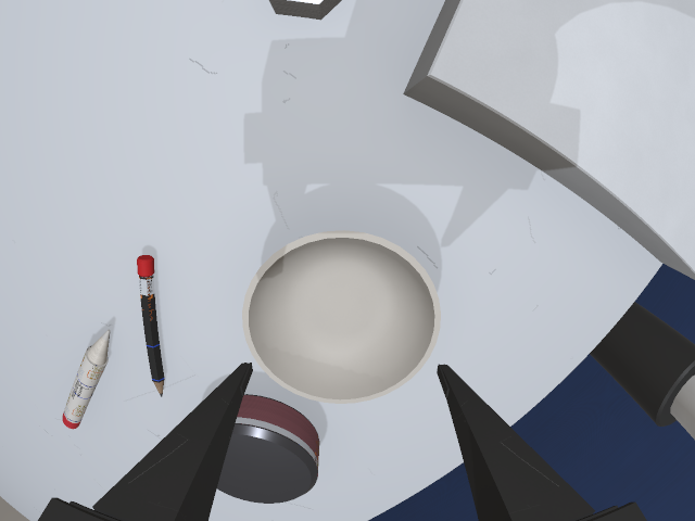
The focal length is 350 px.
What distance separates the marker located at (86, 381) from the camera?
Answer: 7.1 inches
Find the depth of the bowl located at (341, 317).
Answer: 7.1 inches
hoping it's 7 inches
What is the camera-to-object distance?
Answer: 7.1 inches
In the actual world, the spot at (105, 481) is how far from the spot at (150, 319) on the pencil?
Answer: 10.2 inches
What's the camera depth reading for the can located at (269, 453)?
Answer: 6.9 inches
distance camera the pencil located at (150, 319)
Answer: 6.9 inches
